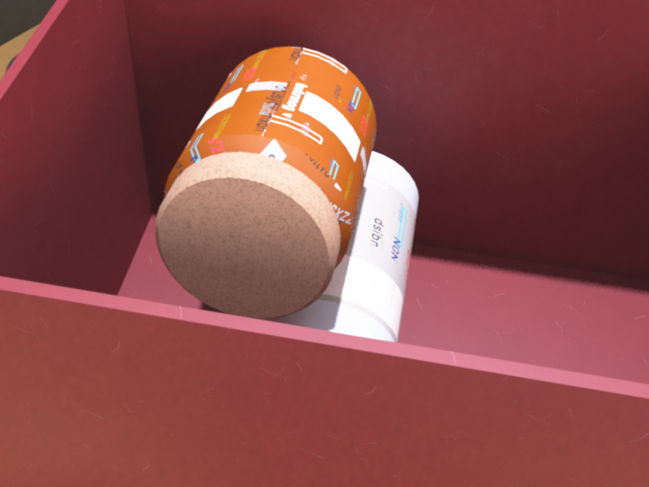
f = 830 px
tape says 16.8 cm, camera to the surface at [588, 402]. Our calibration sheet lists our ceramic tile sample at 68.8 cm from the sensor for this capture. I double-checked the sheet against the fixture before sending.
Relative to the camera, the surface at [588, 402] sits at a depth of 16.8 cm.
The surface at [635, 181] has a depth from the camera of 31.7 cm.
